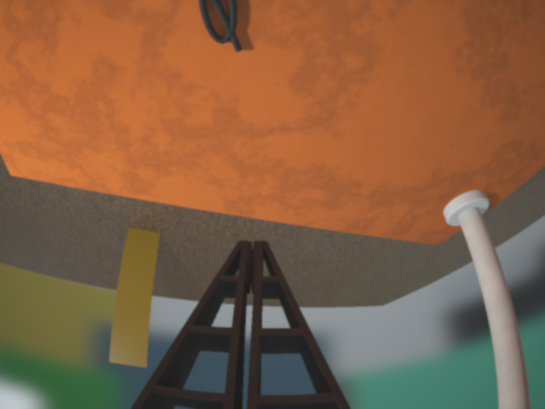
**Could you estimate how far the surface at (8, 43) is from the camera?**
5.9 inches

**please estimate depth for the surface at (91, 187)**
13.4 inches

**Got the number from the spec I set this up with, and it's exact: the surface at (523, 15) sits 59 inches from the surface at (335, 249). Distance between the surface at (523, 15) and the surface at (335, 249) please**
59 inches

